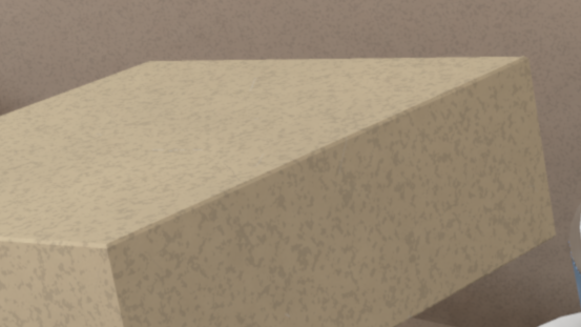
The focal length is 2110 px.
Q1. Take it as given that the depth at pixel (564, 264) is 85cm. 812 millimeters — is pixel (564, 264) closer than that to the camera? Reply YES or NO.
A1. NO.

